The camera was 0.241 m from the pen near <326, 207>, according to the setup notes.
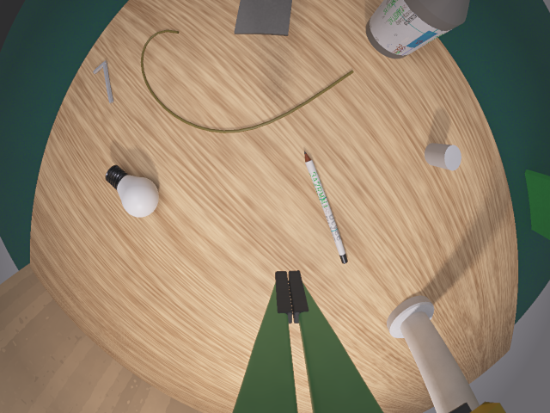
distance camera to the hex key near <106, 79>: 0.202 m.
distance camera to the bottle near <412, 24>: 0.113 m.
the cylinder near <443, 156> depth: 0.185 m.
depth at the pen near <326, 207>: 0.241 m.
